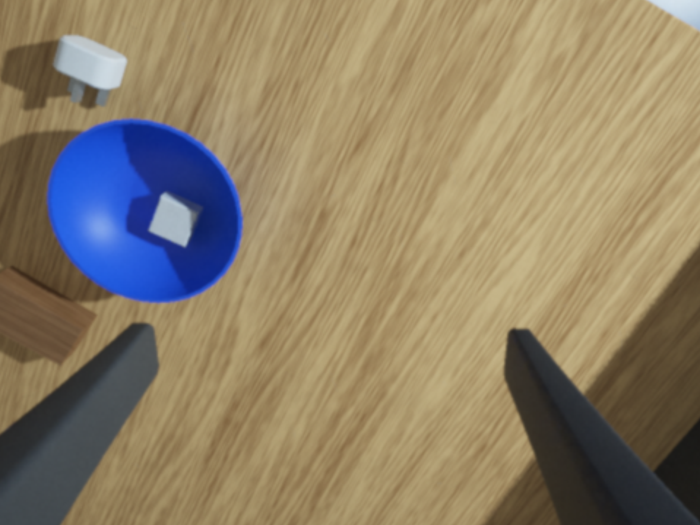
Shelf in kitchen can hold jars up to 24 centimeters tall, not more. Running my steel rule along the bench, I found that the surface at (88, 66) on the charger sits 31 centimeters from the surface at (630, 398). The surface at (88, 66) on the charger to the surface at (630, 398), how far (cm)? Straight line: 31cm.
